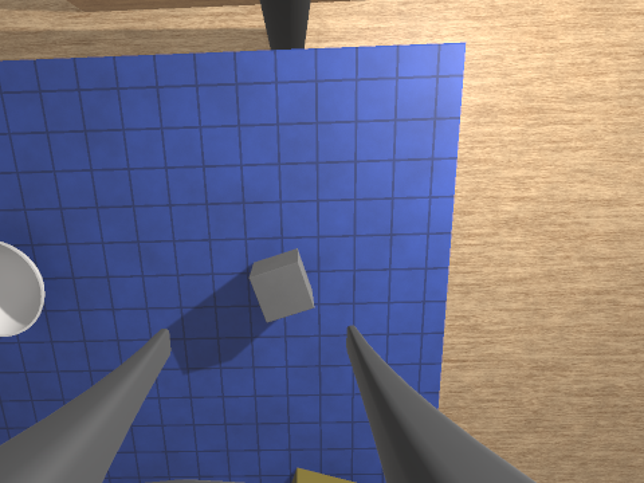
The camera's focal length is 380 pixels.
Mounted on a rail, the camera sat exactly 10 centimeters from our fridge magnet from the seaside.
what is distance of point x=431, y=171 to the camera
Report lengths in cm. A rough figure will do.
46 centimeters
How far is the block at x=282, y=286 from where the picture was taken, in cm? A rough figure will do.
42 centimeters
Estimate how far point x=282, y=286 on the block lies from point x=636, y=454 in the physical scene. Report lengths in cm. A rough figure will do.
163 centimeters
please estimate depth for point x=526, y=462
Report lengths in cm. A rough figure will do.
139 centimeters
